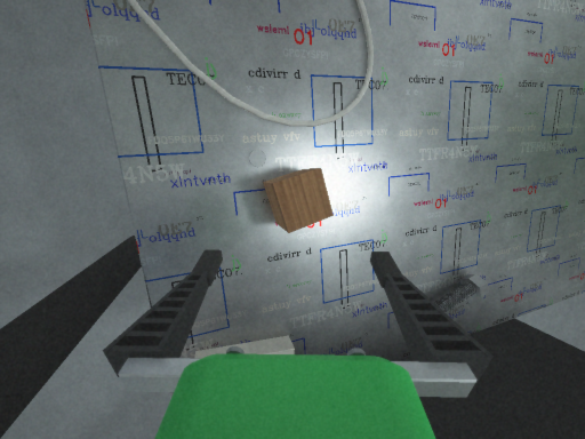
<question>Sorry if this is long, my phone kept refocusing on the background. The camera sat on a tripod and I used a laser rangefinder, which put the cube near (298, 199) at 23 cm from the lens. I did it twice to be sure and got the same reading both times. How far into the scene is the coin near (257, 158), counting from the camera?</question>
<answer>25.9 cm</answer>
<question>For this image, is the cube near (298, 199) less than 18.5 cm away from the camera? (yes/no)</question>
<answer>no</answer>
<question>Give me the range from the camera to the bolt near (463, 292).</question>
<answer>36.9 cm</answer>
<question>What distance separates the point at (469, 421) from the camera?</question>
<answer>50 cm</answer>
